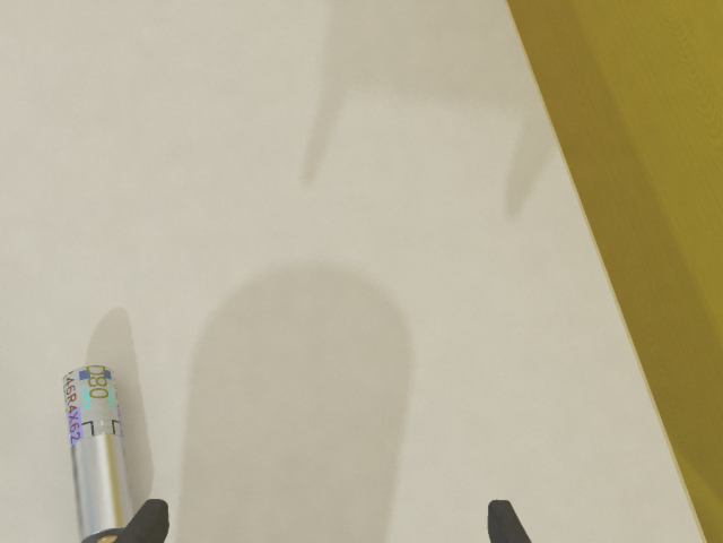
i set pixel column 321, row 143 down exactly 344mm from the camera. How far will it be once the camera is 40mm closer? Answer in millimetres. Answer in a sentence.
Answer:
That comes to 304mm.
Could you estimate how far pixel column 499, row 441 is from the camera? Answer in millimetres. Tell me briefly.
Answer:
Depth: 258mm.
